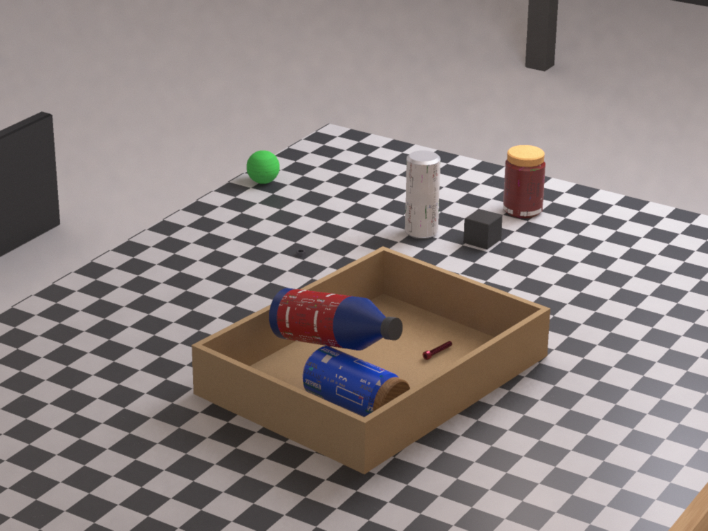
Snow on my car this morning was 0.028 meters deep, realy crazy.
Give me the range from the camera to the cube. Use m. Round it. 2.8 meters
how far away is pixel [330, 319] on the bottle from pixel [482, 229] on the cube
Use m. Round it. 0.5 meters
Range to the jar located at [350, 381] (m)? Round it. 2.3 meters
